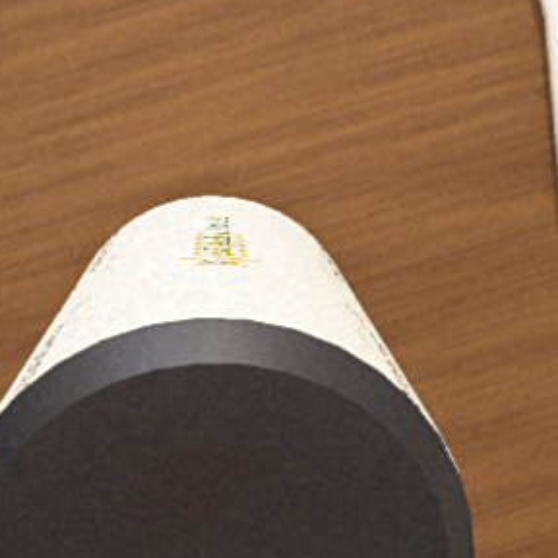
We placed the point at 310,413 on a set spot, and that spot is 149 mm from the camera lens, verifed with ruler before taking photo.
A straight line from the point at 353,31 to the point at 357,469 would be 179 mm long.
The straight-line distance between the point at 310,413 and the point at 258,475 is 13 mm.
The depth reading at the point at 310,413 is 149 mm.
